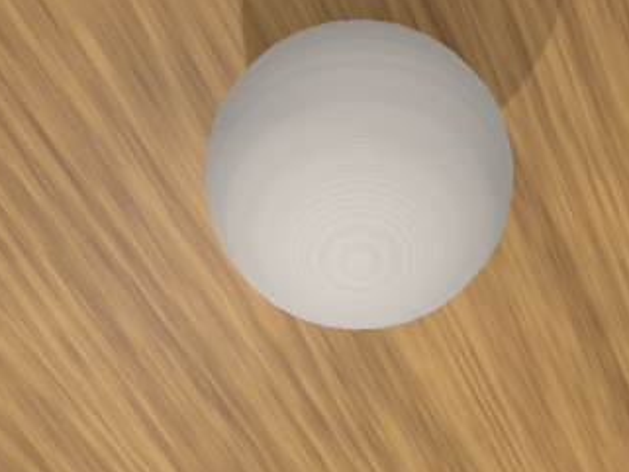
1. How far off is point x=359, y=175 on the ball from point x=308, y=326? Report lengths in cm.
10.5cm
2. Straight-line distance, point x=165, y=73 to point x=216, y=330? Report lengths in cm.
7.8cm
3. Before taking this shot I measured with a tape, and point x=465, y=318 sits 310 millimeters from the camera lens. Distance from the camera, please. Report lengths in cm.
31cm
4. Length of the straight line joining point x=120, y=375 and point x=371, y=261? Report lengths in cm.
12.9cm
